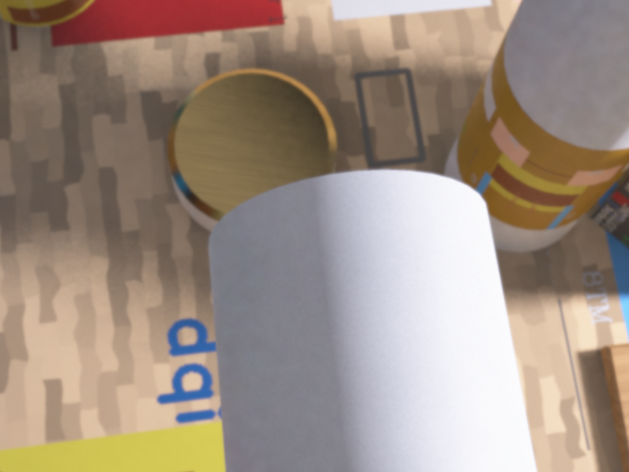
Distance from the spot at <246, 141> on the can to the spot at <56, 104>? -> 113 mm
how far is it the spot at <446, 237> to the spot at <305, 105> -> 303 mm
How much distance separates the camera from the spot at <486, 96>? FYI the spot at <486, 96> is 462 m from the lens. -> Roughly 462 mm. The 462 m figure must have the wrong number or unit.
